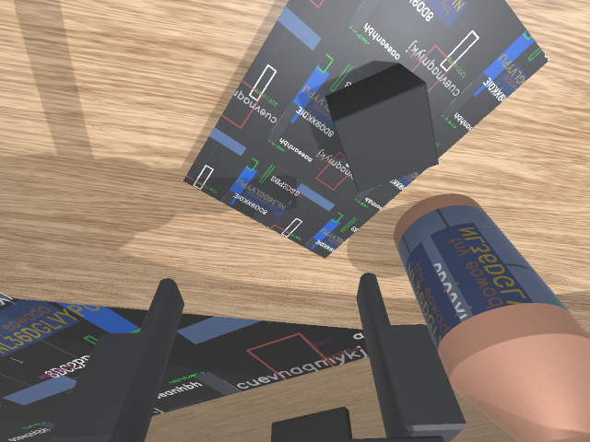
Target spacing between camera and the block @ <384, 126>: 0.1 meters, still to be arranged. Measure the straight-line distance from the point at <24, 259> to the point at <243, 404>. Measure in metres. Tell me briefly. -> 2.196 meters or so.
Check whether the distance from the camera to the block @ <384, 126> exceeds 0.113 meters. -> Yes.
